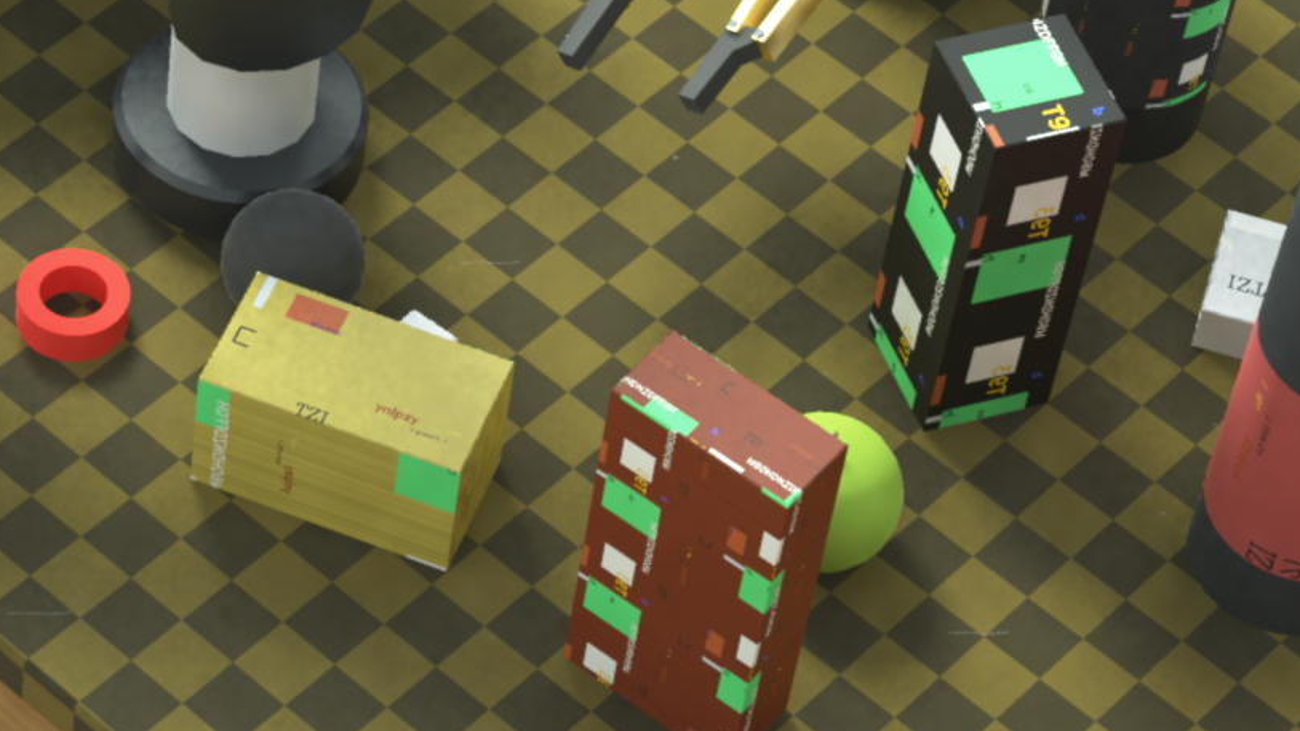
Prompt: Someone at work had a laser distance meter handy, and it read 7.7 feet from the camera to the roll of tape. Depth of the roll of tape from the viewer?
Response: 7.7 feet.

